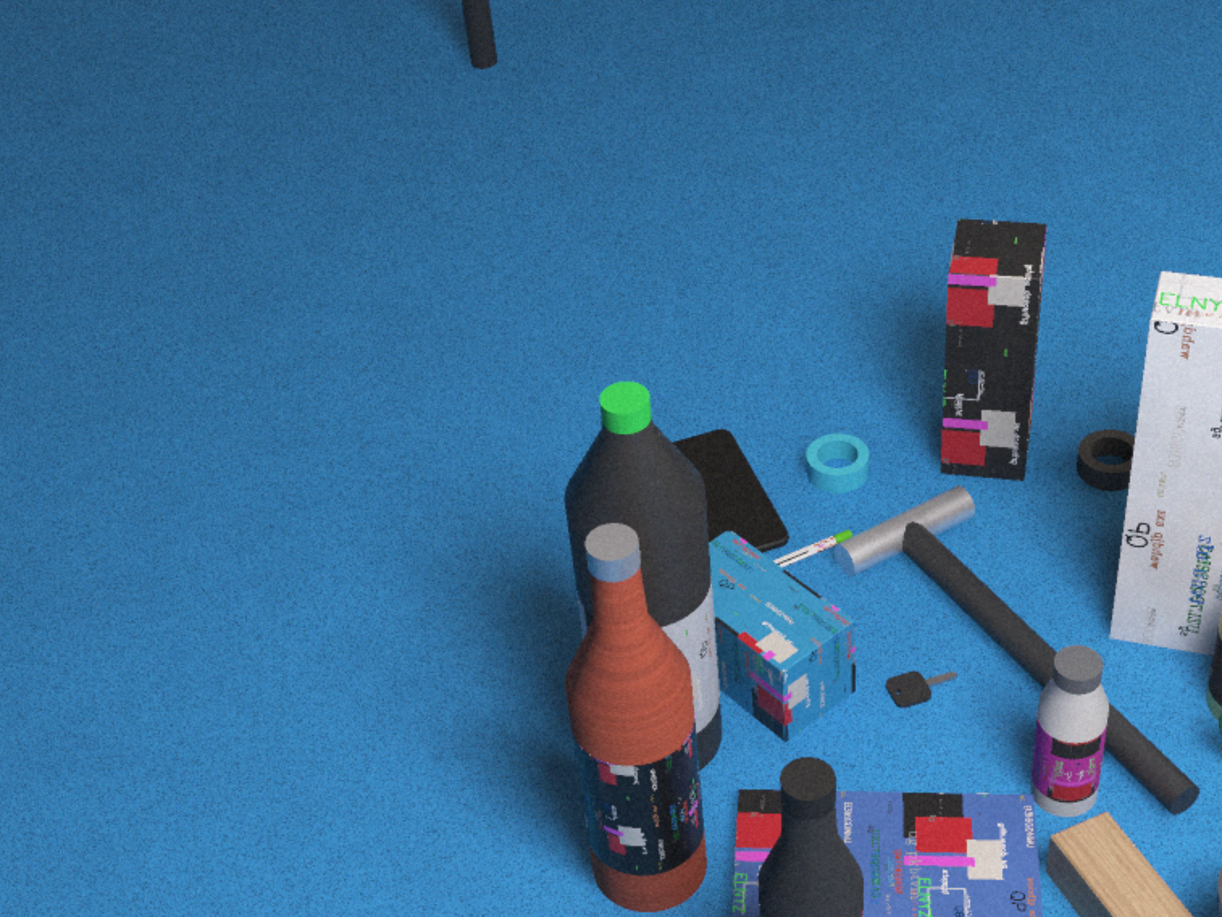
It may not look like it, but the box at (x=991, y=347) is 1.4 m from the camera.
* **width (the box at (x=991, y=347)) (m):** 0.06
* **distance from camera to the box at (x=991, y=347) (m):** 1.4
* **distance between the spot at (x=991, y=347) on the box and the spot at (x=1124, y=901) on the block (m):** 0.41
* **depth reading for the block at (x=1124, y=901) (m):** 1.17
